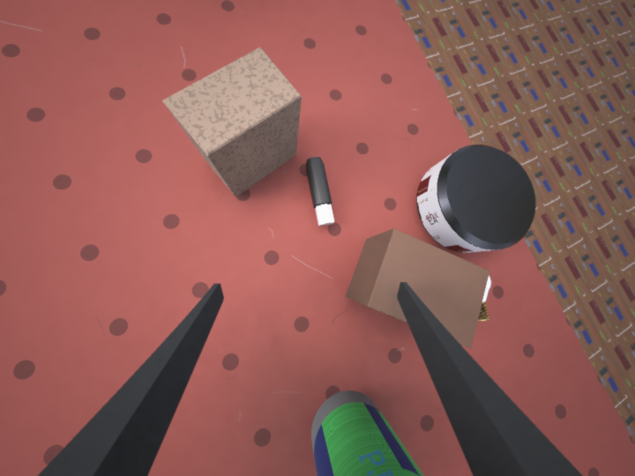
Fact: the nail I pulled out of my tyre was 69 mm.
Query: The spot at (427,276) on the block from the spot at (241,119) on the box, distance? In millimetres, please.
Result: 138 mm
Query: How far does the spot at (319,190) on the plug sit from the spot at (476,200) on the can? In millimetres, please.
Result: Close to 117 mm.
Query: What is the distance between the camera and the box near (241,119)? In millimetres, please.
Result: Depth: 113 mm.
